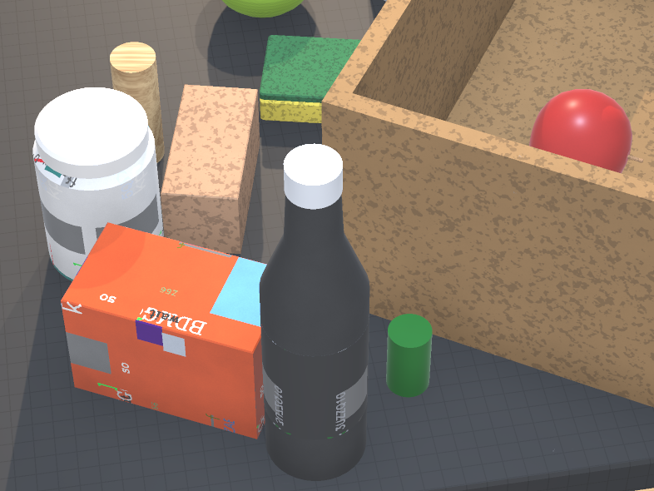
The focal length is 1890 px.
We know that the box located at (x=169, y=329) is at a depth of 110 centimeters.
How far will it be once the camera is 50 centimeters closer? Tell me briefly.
It works out to 60 centimeters.

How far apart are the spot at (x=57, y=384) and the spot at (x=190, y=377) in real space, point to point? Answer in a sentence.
The direct distance between the spot at (x=57, y=384) and the spot at (x=190, y=377) works out to 10.1 centimeters.

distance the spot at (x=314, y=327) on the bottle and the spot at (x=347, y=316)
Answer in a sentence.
Taking depth into account, the spot at (x=314, y=327) on the bottle and the spot at (x=347, y=316) are 1.9 centimeters apart.

